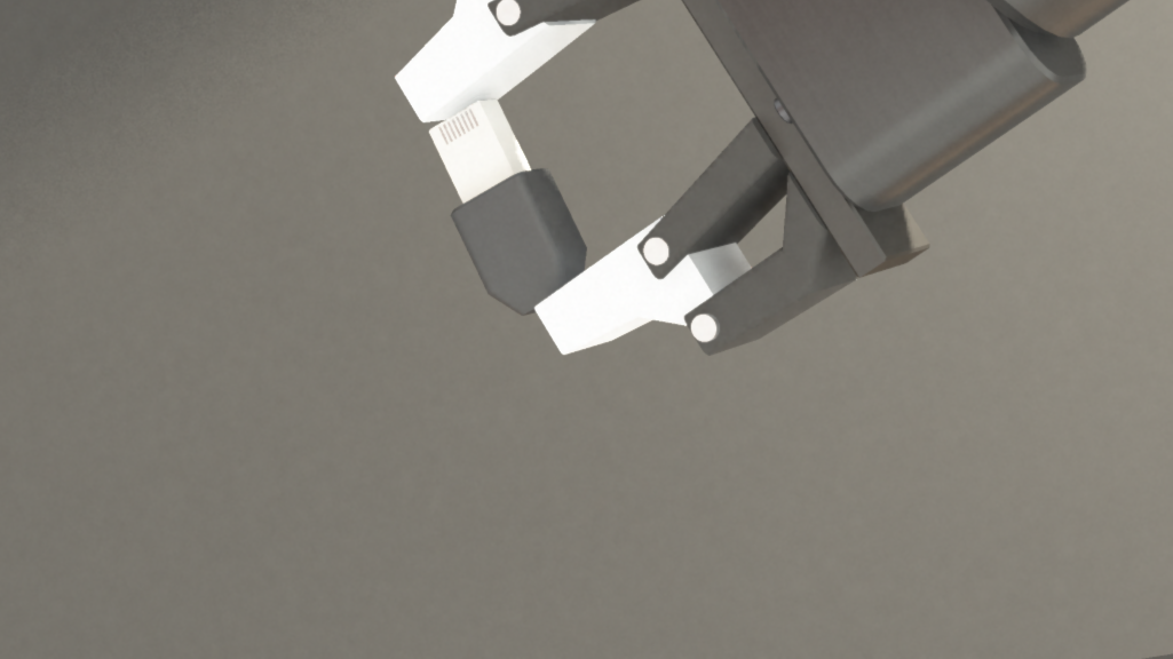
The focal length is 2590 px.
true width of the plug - 1.9 centimeters
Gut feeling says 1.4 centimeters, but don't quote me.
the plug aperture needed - 1.9 centimeters
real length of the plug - 3.6 centimeters
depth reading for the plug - 44.9 centimeters
